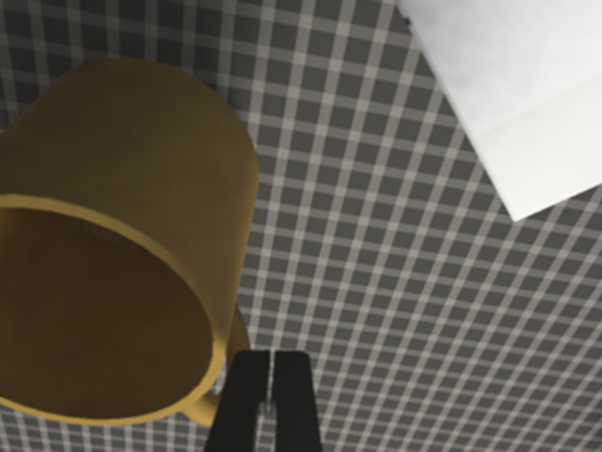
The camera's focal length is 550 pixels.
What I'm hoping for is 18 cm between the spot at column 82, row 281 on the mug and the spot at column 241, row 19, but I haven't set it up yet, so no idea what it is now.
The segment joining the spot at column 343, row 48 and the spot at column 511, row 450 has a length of 24.2 cm.
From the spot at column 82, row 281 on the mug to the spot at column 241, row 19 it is 10.6 cm.
